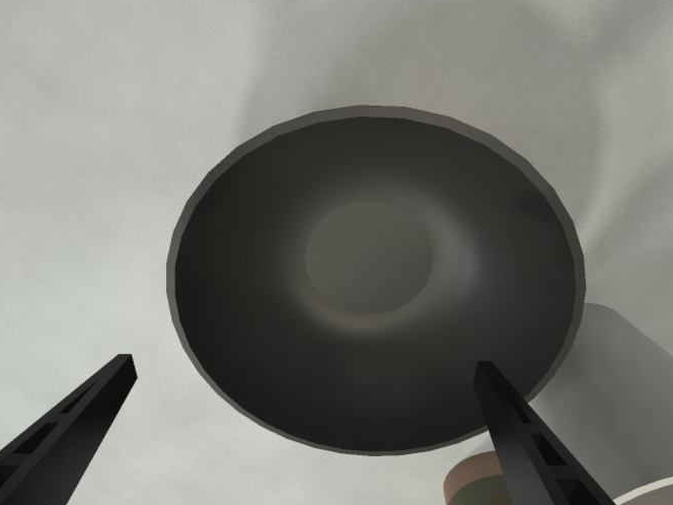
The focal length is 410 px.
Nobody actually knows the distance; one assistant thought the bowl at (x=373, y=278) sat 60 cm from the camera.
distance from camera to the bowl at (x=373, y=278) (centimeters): 18.7
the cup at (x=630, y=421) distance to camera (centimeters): 12.5
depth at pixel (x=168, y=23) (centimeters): 15.1
